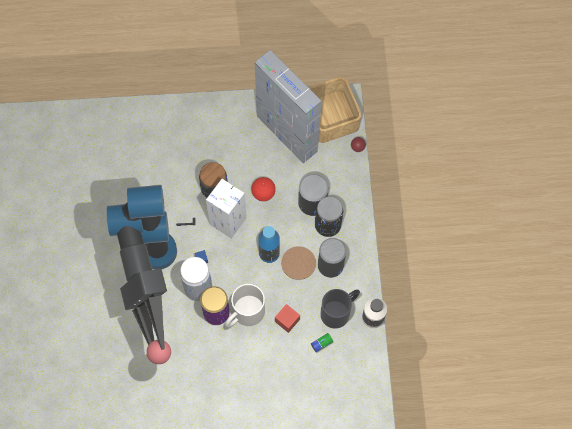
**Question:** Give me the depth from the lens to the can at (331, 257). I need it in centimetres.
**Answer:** 274 cm

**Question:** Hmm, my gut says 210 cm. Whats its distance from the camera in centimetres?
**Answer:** 274 cm

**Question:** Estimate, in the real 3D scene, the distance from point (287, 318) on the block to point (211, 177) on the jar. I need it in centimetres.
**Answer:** 40 cm

